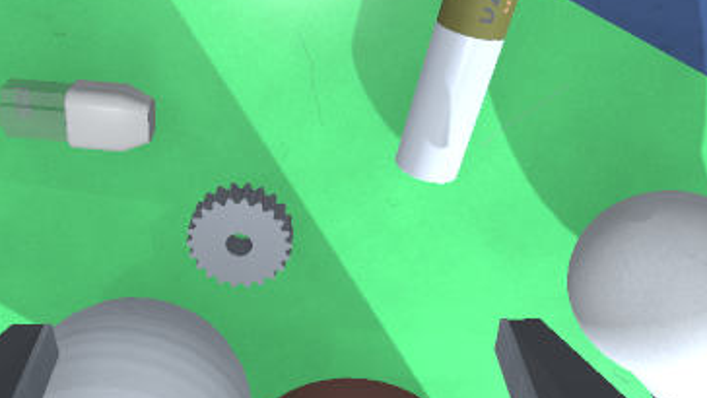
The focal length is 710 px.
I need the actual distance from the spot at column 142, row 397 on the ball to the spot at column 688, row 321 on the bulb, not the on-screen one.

Around 0.11 m.

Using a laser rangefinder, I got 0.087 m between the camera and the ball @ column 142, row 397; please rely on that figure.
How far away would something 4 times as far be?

0.348 m.

